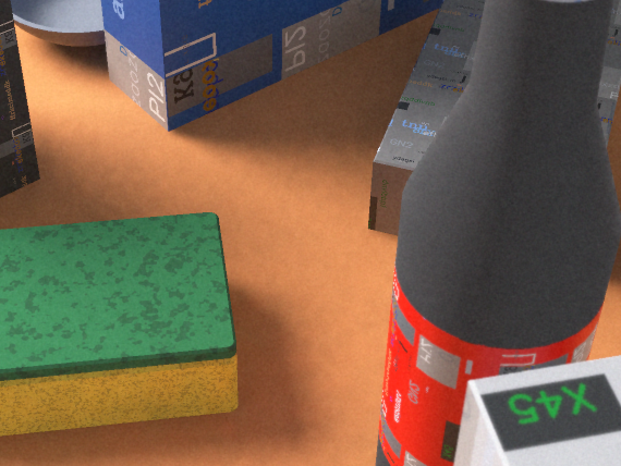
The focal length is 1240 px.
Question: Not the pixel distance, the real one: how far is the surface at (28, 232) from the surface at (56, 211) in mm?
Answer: approx 64 millimetres

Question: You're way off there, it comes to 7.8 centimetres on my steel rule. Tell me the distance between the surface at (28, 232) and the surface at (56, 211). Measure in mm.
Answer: 78 millimetres

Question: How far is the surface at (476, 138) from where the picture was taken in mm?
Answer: The depth is 372 millimetres.

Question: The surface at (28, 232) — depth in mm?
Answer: 575 millimetres from the camera.

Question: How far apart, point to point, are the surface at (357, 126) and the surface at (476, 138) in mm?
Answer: 341 millimetres

